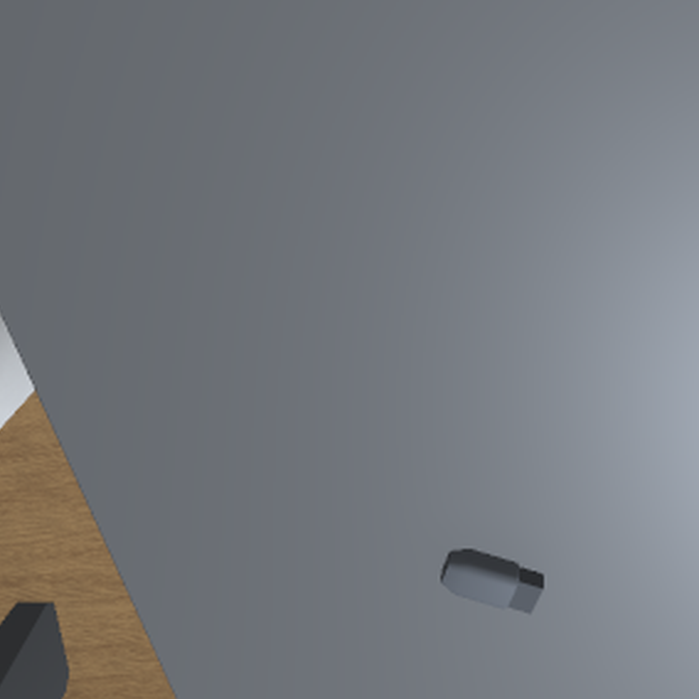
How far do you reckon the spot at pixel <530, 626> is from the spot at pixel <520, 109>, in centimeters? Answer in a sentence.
My estimate is 18.2 cm.
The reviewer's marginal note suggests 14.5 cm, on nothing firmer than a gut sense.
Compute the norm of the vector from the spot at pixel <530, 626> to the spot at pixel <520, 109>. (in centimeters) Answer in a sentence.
The distance is about 18.2 cm.
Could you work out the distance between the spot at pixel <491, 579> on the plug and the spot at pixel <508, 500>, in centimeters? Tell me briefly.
Around 2.7 cm, point to point.
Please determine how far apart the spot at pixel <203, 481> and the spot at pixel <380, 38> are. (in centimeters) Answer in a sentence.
I'd say 15.7 cm.
